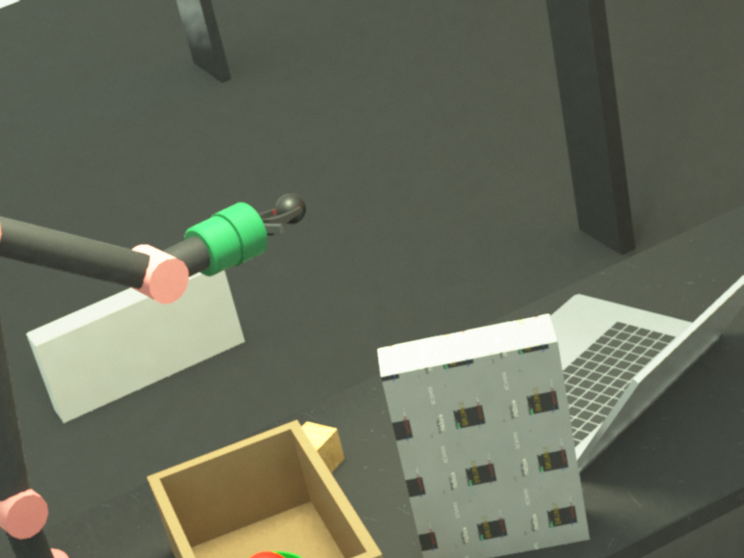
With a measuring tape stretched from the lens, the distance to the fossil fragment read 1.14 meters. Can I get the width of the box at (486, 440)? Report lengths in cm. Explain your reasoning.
Depth ≈ 179.1 cm
Endpoints: (401, 460), (571, 426)
Span in the image = √((571 - 401)² + (460 - 426)²) = 173 px
Focal length ≈ 1600 px
Actual span = depth × span in the image / focal length = 179.1 × 173 / 1600 = 19.4 cm
